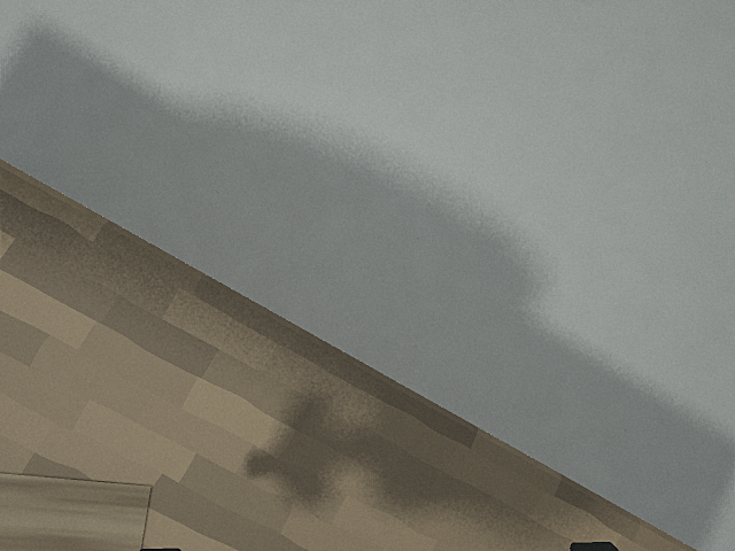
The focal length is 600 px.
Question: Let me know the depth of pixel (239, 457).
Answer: 19.7 centimetres

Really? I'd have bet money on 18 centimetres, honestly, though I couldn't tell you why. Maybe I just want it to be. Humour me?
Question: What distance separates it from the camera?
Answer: 19.7 centimetres

